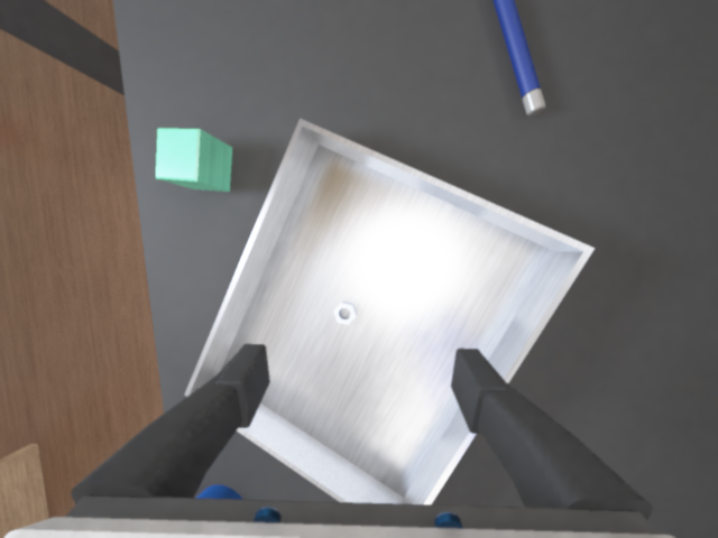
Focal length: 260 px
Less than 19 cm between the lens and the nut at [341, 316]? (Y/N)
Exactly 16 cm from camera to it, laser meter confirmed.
Y.
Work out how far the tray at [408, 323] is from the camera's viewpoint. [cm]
15 cm.
